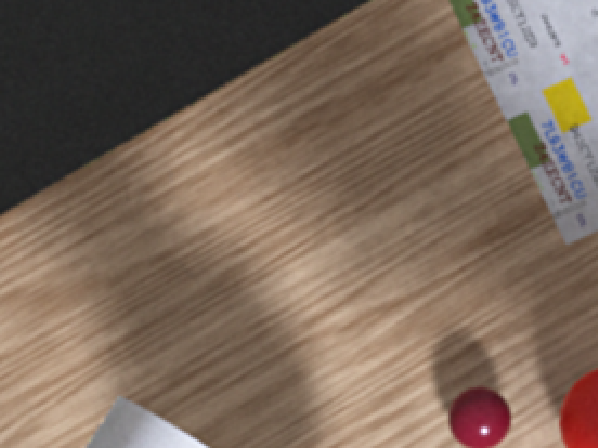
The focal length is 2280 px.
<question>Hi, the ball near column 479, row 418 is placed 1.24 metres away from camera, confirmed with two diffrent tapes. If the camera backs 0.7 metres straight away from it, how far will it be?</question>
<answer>1.94 metres</answer>
